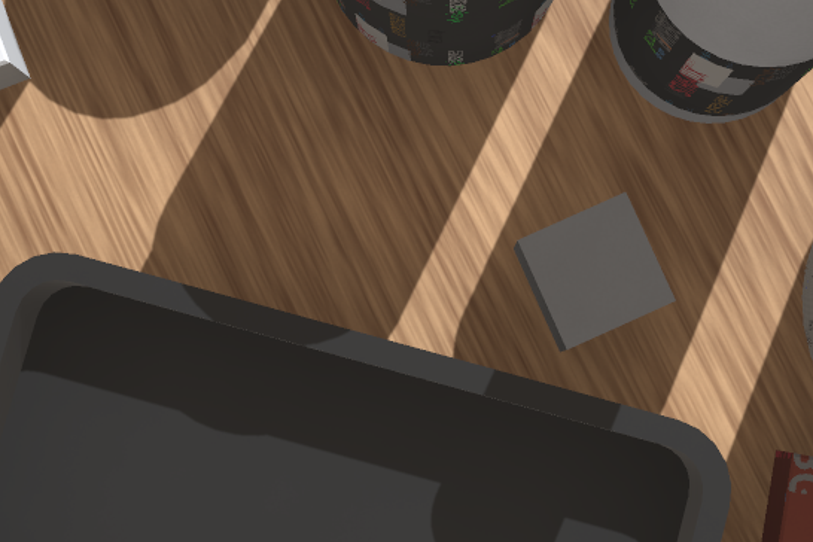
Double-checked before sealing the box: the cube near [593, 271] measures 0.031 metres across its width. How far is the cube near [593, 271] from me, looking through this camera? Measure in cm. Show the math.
True size = 3.1 cm (as stated)
Edges: (536, 297), (649, 246)
Apparent size = √((649 - 536)² + (297 - 246)²) = 124 px
Focal length ≈ 2030 px
Distance = focal length × true size / apparent size = 2030 × 3.1 / 124 = 50.8 cm
